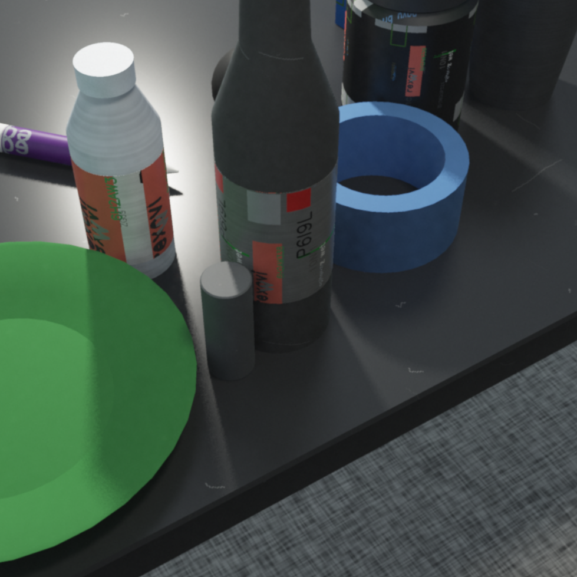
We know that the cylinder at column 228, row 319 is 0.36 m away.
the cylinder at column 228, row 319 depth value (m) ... 0.36
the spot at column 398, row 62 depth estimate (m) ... 0.438
